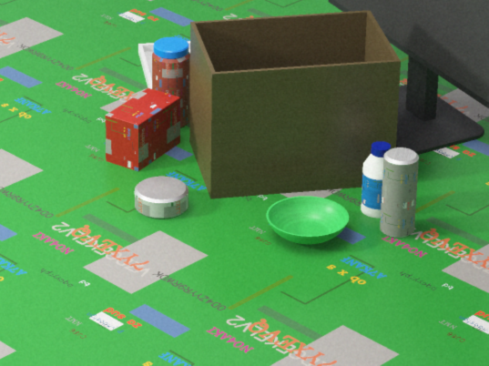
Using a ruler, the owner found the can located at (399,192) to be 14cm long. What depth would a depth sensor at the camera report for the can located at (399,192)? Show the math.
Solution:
Actual span = 14.0 cm (given)
Edges: (396, 238), (401, 148)
Span in the image = √((401 - 396)² + (238 - 148)²) = 90 px
Focal length ≈ 2120 px
Depth = focal length · actual span / span in the image = 2120 · 14.0 / 90 = 329.8 cm
